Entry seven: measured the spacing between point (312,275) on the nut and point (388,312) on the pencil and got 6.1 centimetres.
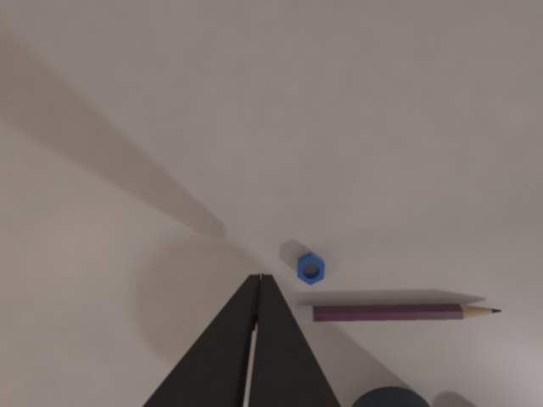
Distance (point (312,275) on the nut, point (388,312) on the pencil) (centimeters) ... 6.1
